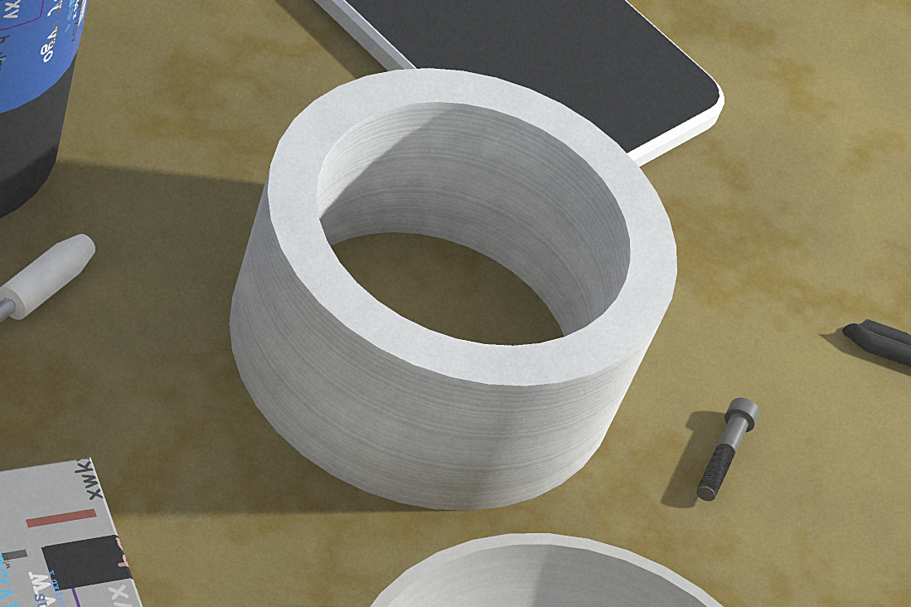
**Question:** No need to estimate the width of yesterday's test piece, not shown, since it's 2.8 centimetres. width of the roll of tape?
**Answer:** roughly 9.6 centimetres

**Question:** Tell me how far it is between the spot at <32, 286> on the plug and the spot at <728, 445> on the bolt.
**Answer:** roughly 17.4 centimetres

